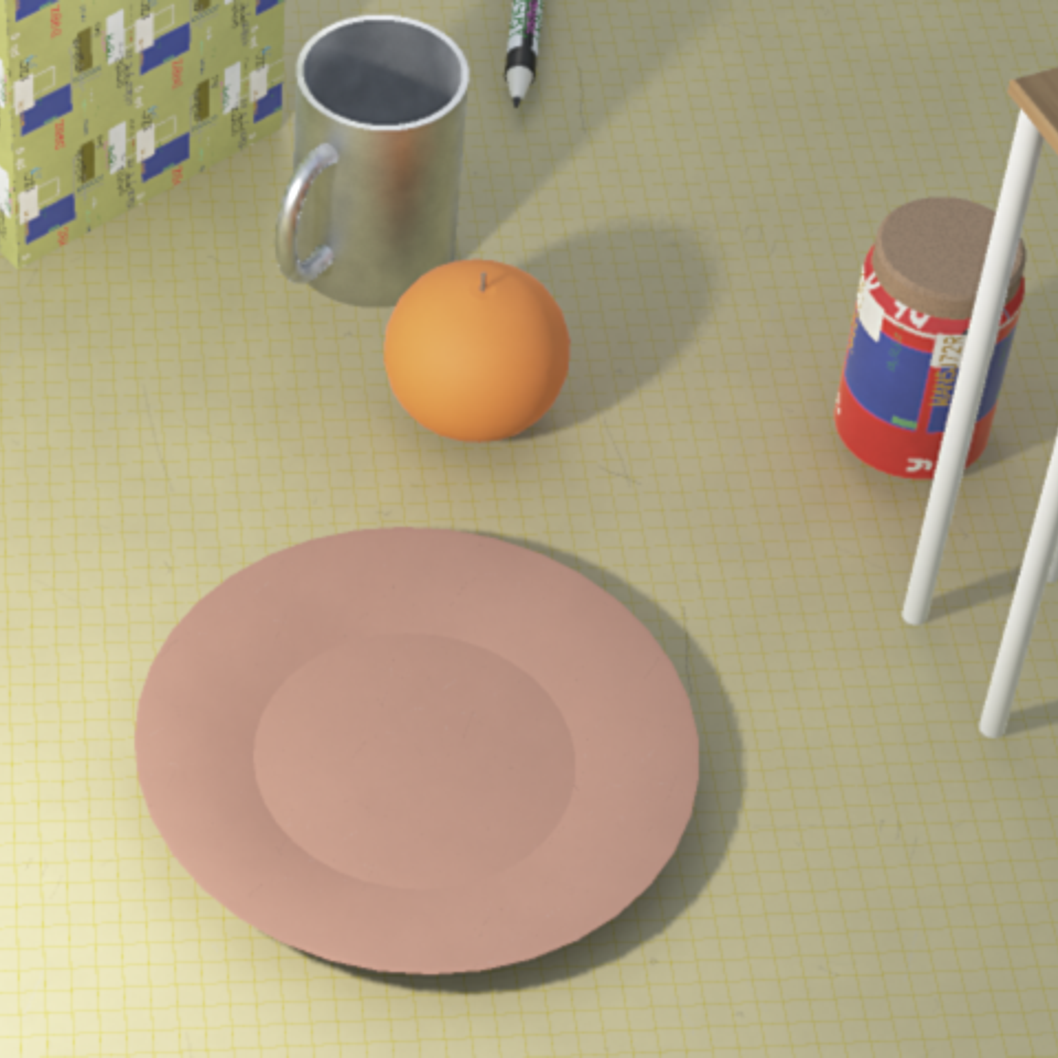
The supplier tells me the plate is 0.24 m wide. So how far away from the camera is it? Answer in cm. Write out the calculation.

True size: about 24.0 cm (given)
Edges: (135, 750), (697, 750)
Apparent size = 697 - 135 = 562 px
Focal length: about 3600 px
Distance = focal length * true size / apparent size = 3600 * 24.0 / 562 = 153.7 cm
